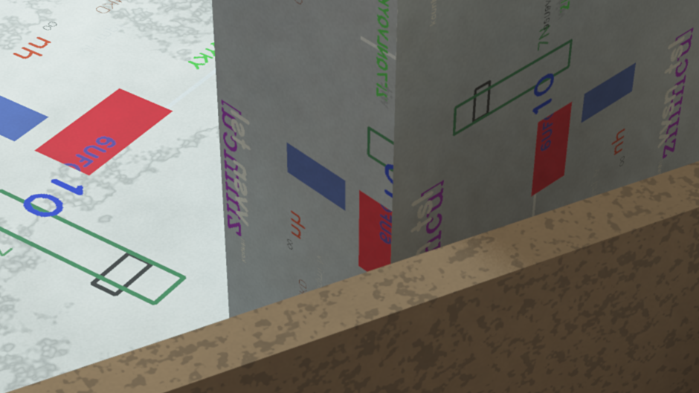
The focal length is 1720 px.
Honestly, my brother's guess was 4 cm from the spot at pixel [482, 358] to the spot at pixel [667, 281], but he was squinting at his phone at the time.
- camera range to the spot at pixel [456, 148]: 41 cm
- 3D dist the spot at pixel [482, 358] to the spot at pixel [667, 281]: 4.6 cm
